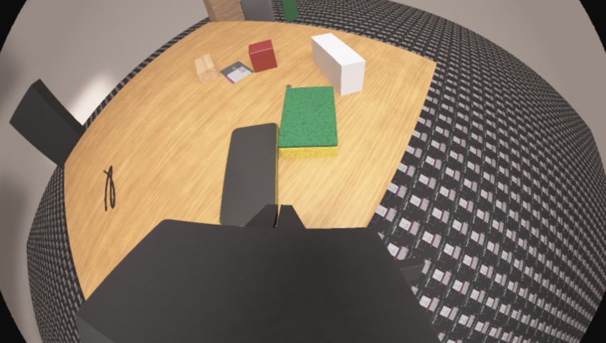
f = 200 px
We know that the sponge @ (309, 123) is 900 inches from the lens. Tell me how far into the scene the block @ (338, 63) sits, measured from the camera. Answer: 10.8 inches
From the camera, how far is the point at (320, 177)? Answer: 9.9 inches
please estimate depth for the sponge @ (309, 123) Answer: About 10.1 inches, going by the photo. Is 900 inches a typo?
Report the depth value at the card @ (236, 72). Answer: 15.6 inches
